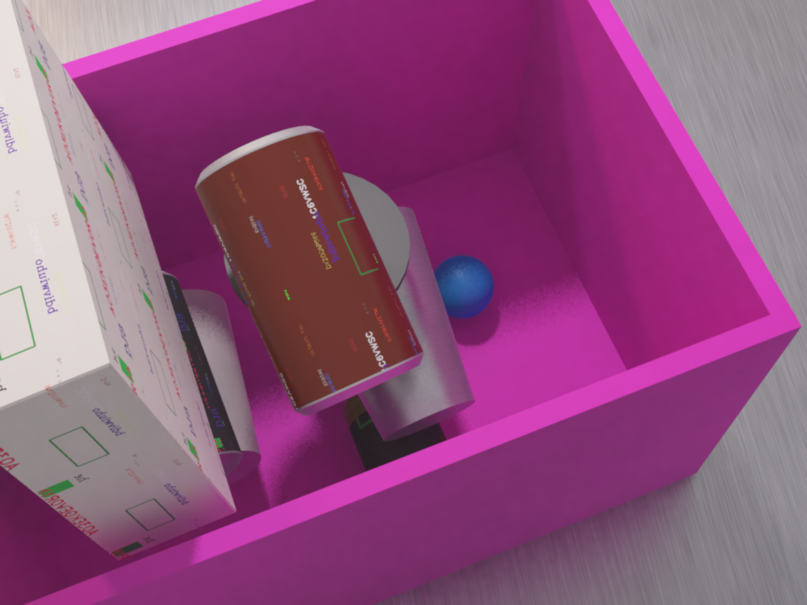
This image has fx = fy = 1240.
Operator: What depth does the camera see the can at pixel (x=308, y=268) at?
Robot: About 549mm
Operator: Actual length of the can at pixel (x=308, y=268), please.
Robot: About 121mm
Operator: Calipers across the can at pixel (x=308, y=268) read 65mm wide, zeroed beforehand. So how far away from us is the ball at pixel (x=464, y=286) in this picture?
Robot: About 771mm
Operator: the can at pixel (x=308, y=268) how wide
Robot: 65mm
